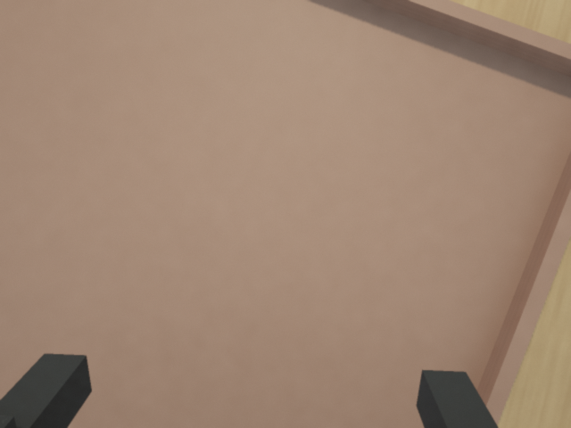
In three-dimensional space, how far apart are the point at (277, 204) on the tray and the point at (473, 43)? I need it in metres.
0.104

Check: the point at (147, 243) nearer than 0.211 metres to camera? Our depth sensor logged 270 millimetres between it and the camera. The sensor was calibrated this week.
no

